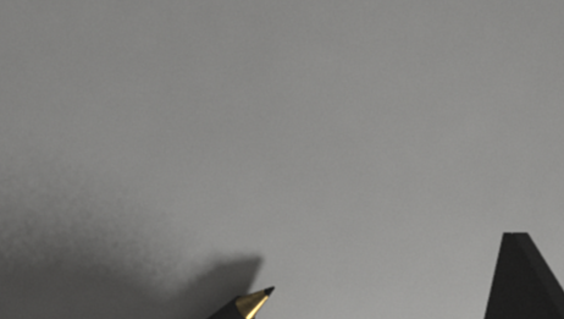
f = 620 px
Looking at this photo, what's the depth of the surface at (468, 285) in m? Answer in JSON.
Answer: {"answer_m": 0.188}
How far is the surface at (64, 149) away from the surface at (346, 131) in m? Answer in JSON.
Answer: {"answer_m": 0.075}
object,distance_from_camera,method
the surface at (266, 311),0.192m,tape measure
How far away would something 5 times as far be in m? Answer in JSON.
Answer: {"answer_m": 0.96}
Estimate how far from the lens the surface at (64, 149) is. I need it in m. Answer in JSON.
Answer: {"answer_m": 0.165}
